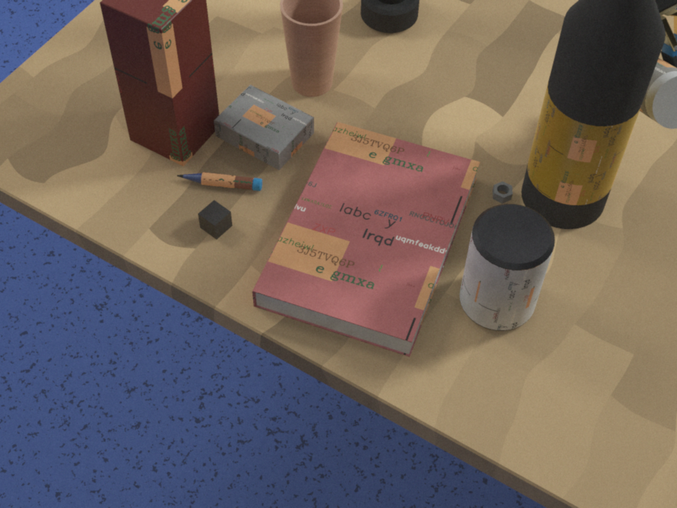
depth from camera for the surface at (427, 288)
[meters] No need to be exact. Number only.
0.99

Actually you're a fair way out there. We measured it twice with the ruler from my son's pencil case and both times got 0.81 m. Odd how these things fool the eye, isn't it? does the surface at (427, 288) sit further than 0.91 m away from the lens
no

